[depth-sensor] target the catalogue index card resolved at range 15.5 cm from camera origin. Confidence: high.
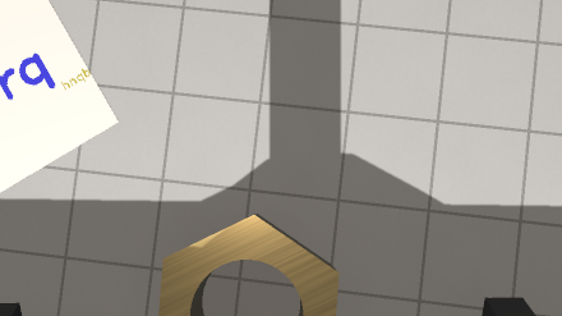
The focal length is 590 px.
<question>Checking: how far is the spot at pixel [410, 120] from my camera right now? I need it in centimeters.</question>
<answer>15 cm</answer>
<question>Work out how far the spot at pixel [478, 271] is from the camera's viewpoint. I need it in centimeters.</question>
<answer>14.7 cm</answer>
